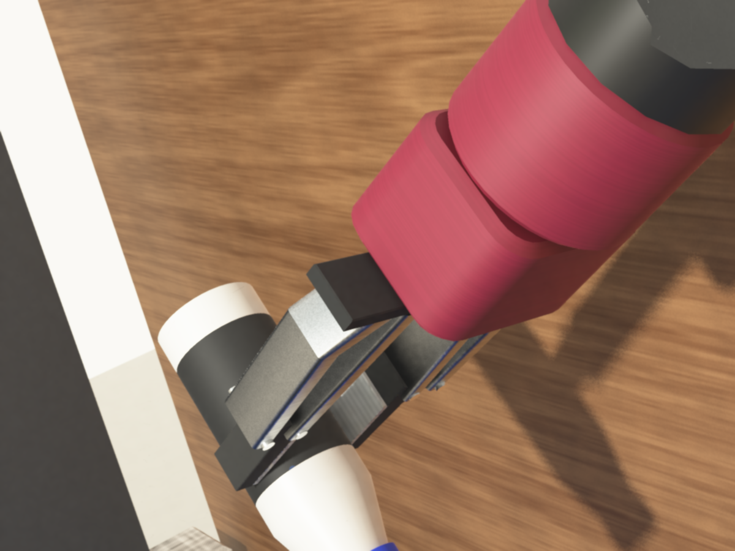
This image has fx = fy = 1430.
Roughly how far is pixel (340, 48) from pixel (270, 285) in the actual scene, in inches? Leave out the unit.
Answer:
8.7
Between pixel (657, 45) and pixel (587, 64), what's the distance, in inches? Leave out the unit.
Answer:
0.8
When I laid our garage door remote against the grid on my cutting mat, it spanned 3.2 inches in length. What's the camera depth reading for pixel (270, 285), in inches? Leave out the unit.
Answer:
35.3
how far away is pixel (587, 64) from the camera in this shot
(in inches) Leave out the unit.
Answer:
14.8
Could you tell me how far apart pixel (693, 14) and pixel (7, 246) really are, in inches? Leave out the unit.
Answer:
29.9
